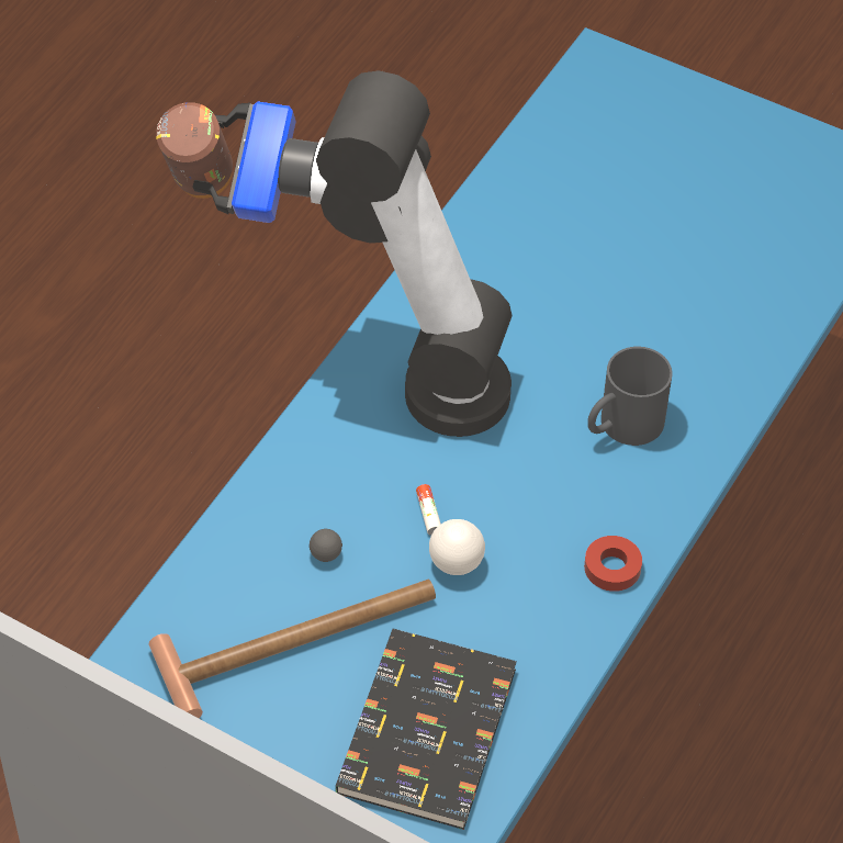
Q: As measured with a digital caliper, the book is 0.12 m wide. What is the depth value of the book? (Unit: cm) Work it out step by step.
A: Real span = 12.0 cm (your figure)
Opposite edges: (363, 706), (489, 747)
Apparent span = √((489 - 363)² + (747 - 706)²) = 133 px
Focal length ≈ 2480 px
Depth = focal length × real span / apparent span = 2480 × 12.0 / 133 = 223.8 cm
